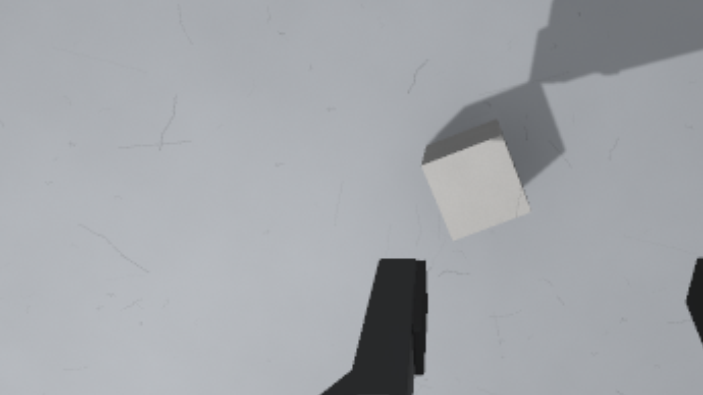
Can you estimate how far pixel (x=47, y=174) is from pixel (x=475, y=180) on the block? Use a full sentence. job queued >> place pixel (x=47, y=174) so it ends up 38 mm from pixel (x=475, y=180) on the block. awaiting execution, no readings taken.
The direct distance between pixel (x=475, y=180) on the block and pixel (x=47, y=174) works out to 154 mm.
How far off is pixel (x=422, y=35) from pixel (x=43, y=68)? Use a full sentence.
Between pixel (x=43, y=68) and pixel (x=422, y=35), the distance is 130 mm.
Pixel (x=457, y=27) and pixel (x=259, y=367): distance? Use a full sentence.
From pixel (x=457, y=27) to pixel (x=259, y=367) it is 149 mm.
